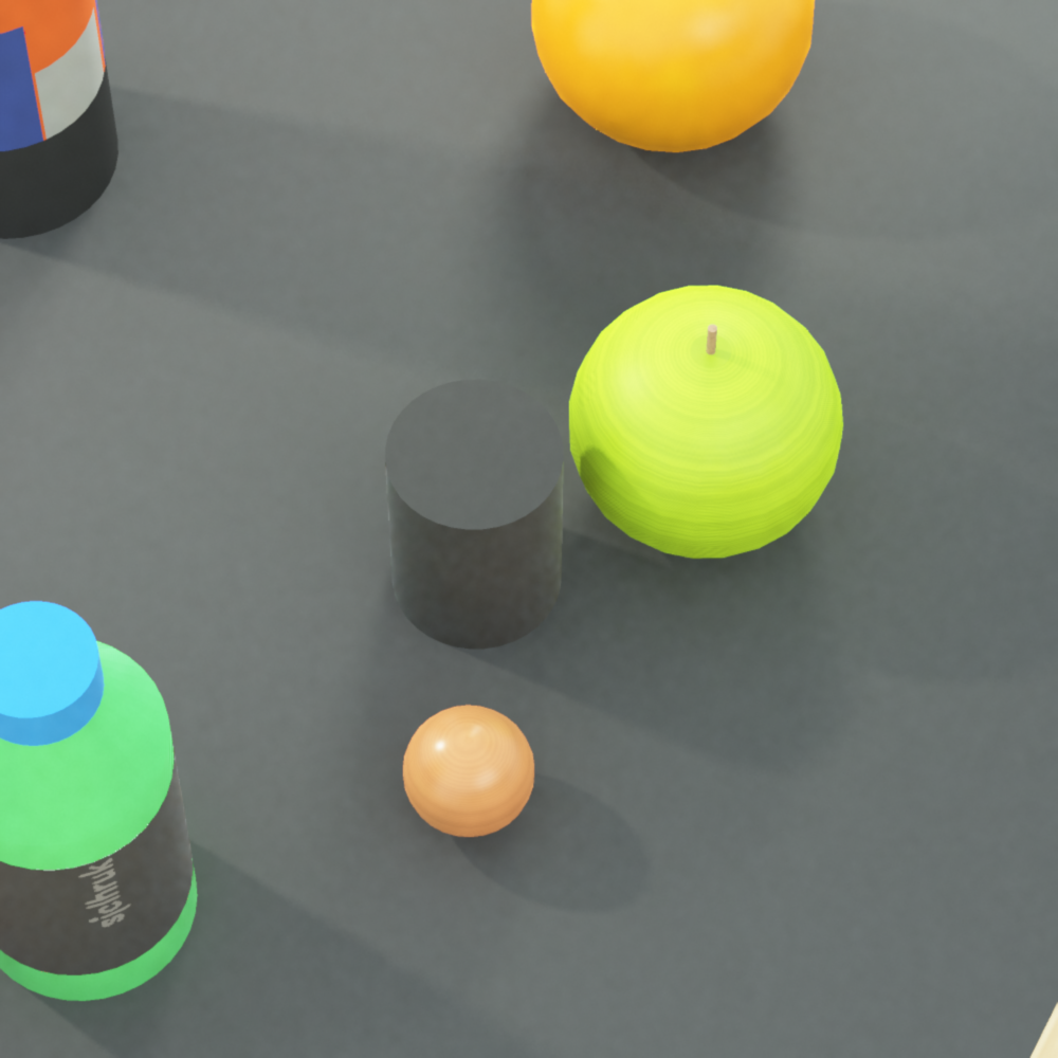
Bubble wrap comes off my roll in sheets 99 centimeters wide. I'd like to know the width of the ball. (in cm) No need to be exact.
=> 3 centimeters
